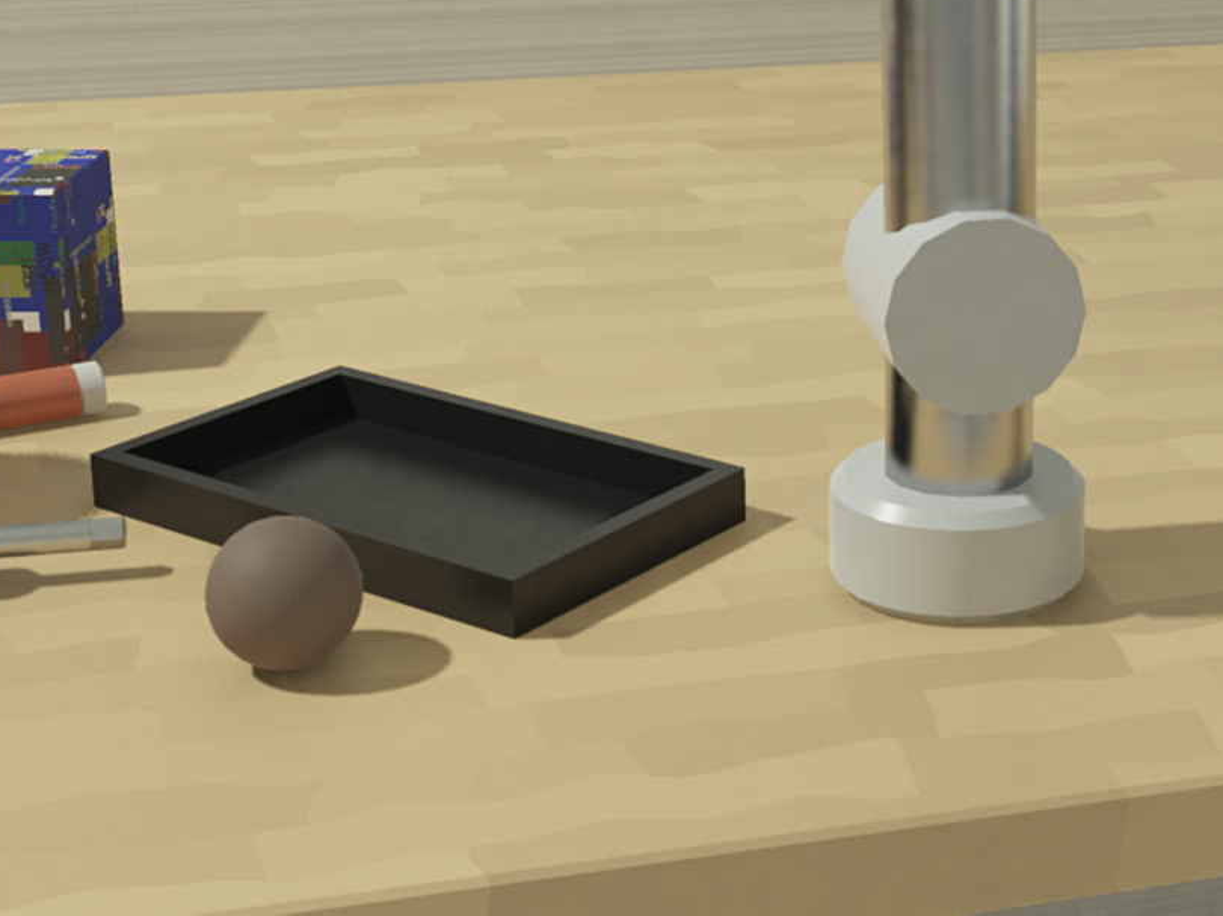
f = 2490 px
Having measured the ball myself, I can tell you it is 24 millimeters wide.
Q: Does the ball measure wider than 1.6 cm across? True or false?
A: true
